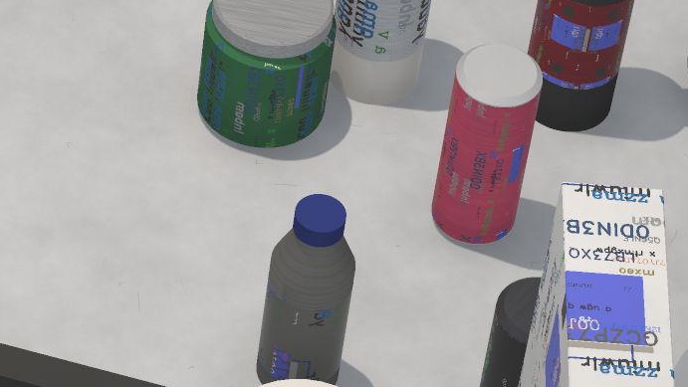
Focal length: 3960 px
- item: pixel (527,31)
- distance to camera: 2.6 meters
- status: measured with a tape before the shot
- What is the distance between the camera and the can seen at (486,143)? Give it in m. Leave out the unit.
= 2.4
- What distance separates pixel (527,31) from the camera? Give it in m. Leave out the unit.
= 2.6
